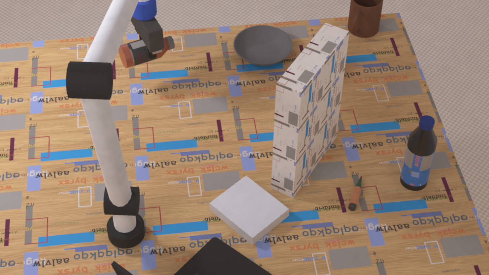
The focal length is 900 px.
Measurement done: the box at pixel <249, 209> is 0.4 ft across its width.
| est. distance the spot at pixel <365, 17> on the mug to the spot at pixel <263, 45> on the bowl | 0.8 ft |
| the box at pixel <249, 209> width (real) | 0.4 ft |
